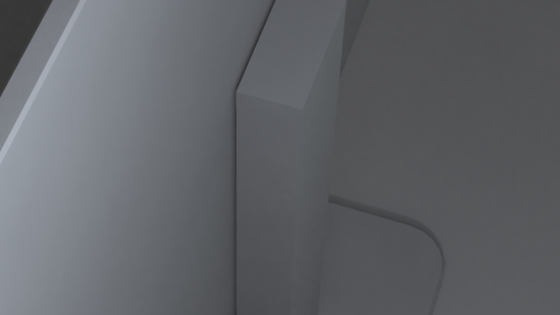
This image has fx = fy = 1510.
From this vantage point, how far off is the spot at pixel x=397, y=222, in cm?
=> 83.3 centimeters.
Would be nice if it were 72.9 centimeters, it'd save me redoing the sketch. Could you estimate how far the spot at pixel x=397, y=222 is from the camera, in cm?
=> 83.3 centimeters.
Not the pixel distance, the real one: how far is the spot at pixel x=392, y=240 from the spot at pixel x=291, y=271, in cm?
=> 19.9 centimeters.
